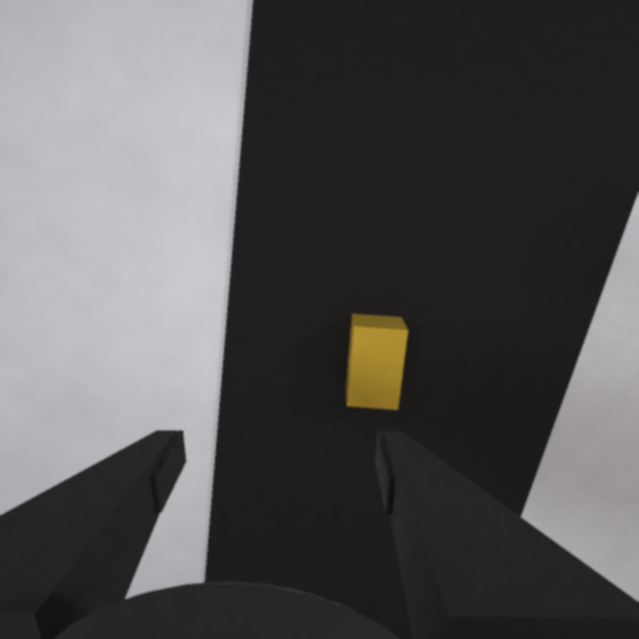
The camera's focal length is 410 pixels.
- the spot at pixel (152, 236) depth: 0.23 metres.
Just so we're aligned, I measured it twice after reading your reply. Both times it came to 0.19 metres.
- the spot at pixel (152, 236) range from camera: 0.19 metres.
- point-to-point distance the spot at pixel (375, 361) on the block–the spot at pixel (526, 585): 0.129 metres.
